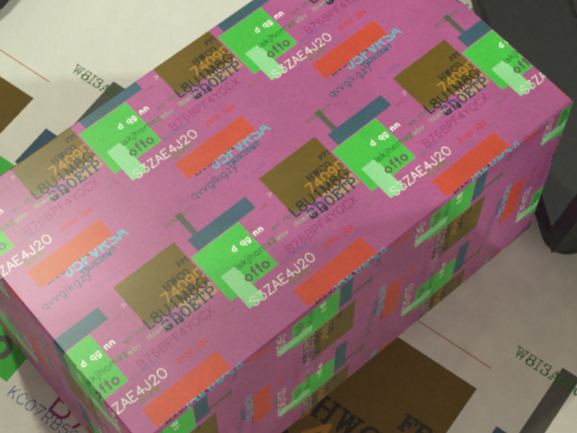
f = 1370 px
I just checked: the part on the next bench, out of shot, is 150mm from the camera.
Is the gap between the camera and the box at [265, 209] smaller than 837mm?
Yes

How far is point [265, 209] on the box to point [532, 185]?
114mm

